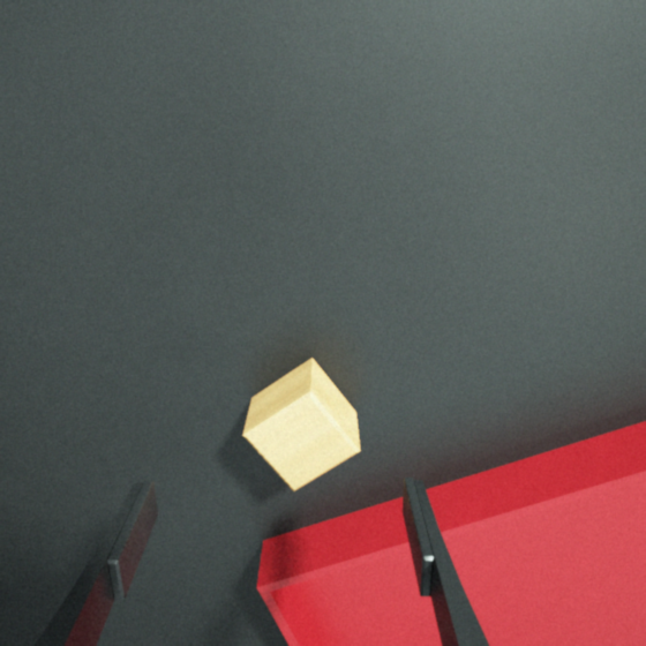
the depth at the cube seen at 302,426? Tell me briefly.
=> The camera is separated from the cube seen at 302,426 by 0.171 m.
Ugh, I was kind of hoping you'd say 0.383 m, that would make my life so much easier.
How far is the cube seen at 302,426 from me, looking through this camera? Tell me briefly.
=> The cube seen at 302,426 sits 0.171 m from the camera.
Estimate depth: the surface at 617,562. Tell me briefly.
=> The distance between the lens and the surface at 617,562 is 0.221 m.
